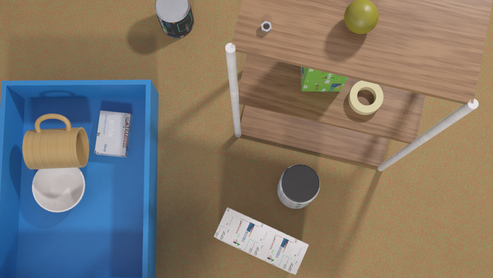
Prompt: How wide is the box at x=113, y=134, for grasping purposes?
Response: approx. 0.069 meters

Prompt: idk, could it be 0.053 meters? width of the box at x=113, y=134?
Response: approx. 0.069 meters

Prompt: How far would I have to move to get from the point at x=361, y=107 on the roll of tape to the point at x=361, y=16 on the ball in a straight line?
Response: approx. 0.333 meters

